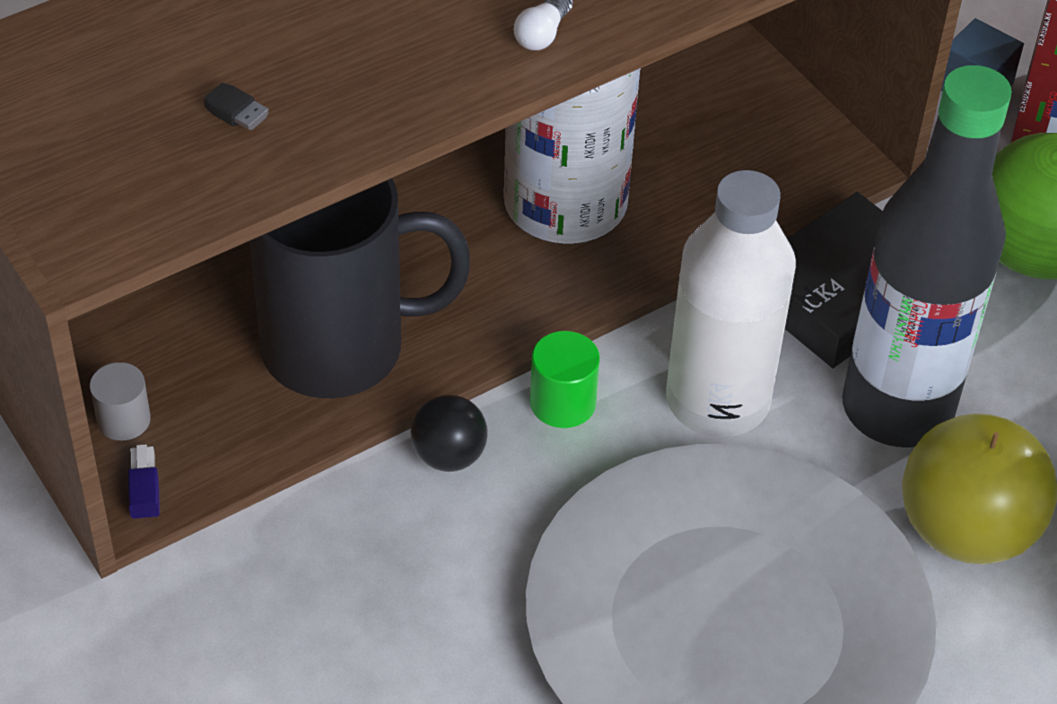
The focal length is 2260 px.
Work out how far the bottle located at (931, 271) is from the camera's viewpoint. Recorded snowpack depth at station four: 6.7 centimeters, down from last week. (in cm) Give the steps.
True span ~ 5.9 cm
Endpoints: (875, 240), (996, 270)
Span in the image = sqrt((996 - 875)**2 + (270 - 240)**2) = 125 px
Distance = focal length * true span / span in the image = 2260 * 5.9 / 125 = 106.7 cm
